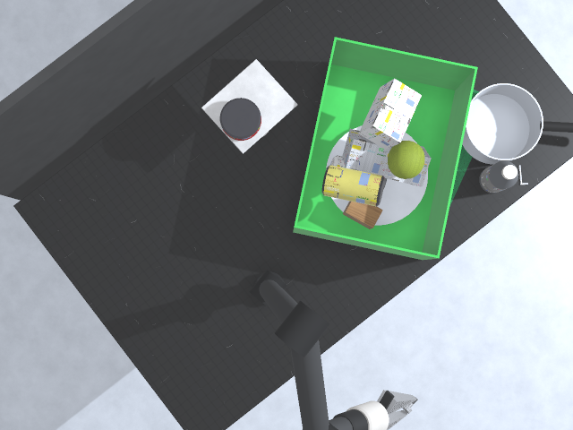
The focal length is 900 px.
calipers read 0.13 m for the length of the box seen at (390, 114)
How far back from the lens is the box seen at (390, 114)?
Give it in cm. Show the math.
Physical size = 13.0 cm (from the question)
Edges: (376, 143), (404, 84)
Size in pixels = √((404 - 376)² + (143 - 84)²) = 65 px
Distance from the camera = focal length × physical size / size in pixels = 900 × 13.0 / 65 = 180.0 cm
